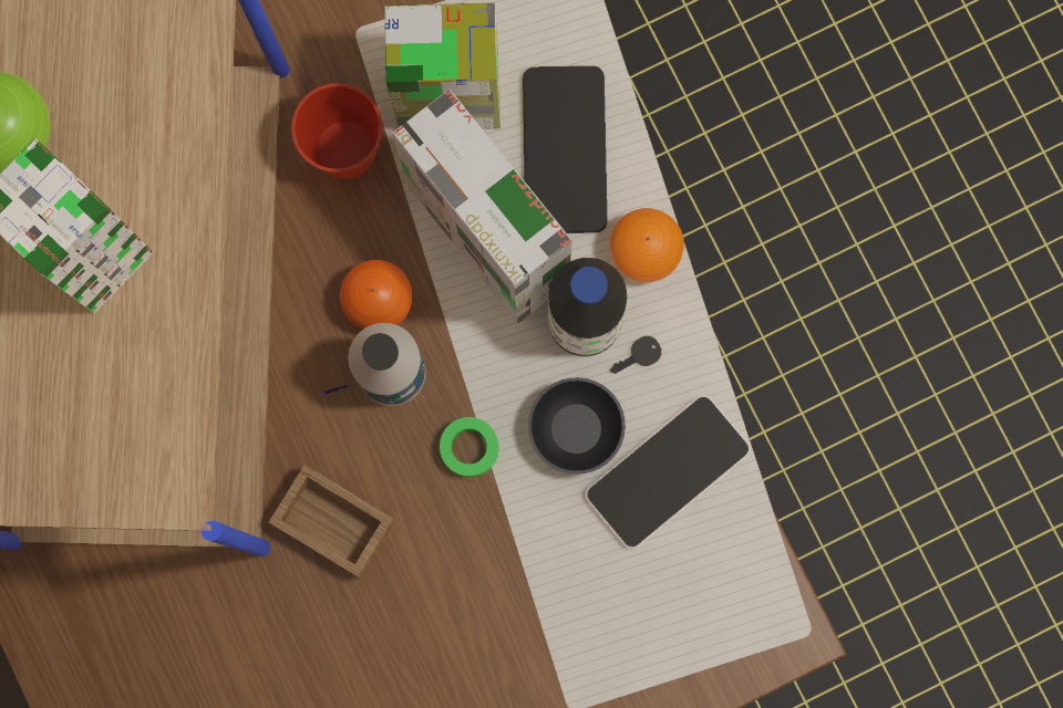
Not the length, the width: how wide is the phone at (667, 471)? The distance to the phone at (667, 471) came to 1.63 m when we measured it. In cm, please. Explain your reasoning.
Distance from the camera: about 163.0 cm (given)
Opposite edges: (642, 441), (692, 502)
Size in pixels = sqrt((692 - 642)^2 + (502 - 441)^2) = 79 px
Focal length: about 2260 px
Physical size = distance from the camera * size in pixels / focal length = 163.0 * 79 / 2260 = 5.7 cm
